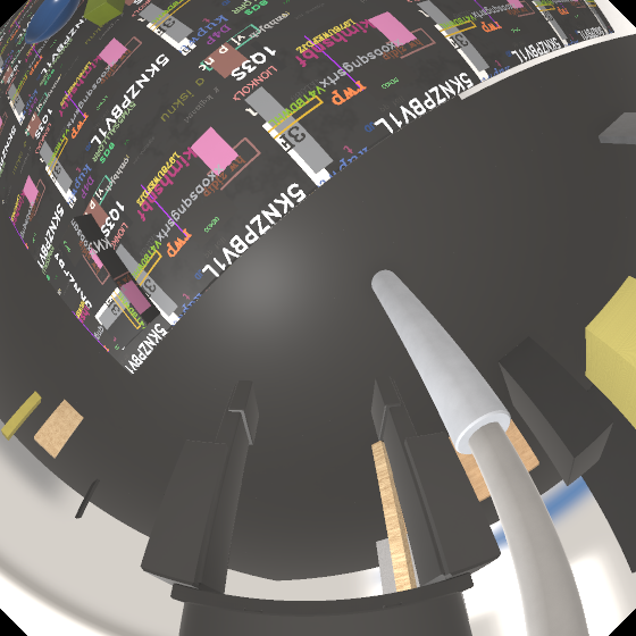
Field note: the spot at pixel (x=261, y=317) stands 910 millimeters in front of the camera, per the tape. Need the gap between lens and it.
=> 910 millimeters
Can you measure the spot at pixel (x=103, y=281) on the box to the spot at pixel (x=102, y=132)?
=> Roughly 145 millimeters
